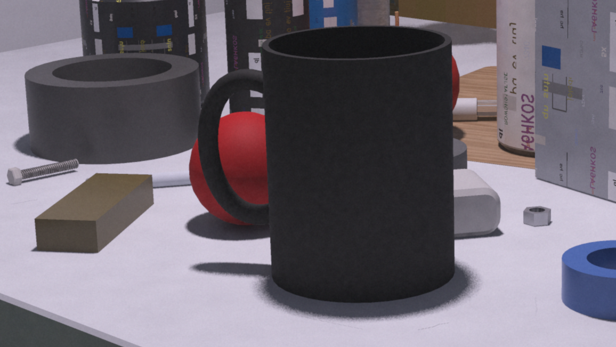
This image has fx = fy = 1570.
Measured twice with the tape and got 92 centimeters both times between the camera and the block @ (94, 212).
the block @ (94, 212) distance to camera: 92 centimeters.
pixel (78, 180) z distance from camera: 106.5 centimeters.
